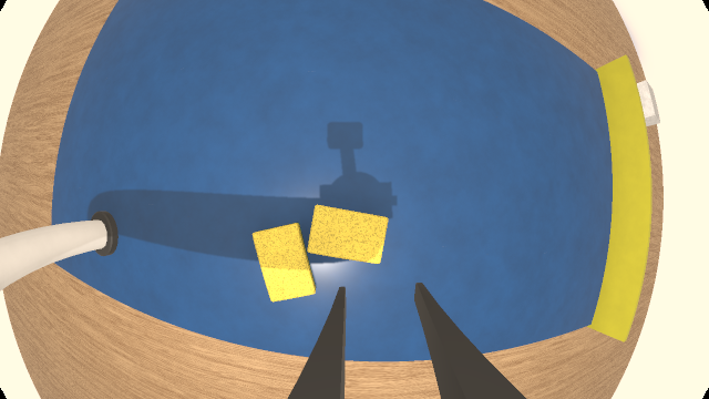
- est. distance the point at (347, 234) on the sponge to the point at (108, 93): 24 inches
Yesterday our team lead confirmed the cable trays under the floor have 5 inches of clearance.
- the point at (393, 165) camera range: 15 inches
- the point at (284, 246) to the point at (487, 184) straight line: 14 inches
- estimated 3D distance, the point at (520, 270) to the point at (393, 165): 13 inches
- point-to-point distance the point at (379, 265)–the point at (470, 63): 17 inches
